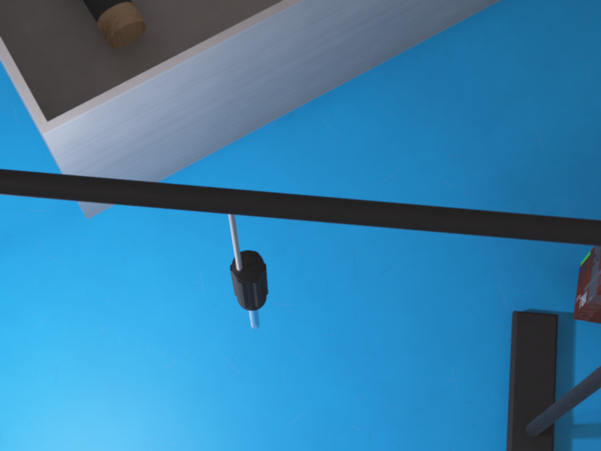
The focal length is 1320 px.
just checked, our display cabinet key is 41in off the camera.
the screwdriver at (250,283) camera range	20.9in.
